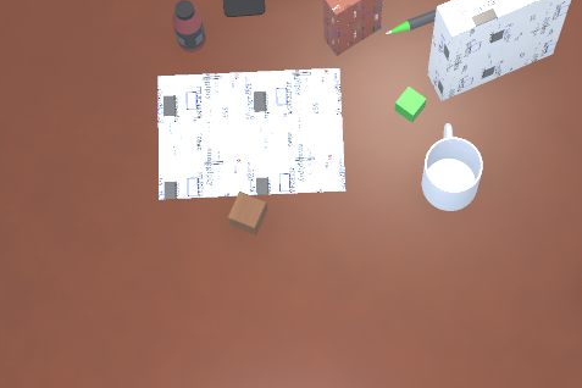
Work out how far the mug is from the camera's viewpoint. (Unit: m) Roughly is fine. 2.5 metres
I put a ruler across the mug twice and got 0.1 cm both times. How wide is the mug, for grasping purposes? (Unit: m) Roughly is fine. That 0.1 cm doesn't fit this picture. I'd estimate 0.1 metres.
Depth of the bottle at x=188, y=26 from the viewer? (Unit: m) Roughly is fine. 2.5 metres
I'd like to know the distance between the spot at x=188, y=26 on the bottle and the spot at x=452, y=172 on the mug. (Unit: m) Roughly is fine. 0.5 metres
